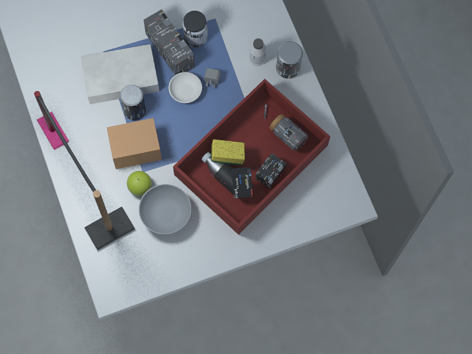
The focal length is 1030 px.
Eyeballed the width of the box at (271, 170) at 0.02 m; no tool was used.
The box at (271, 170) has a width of 0.06 m.
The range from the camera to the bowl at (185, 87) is 3.07 m.
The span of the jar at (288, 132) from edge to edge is 0.06 m.
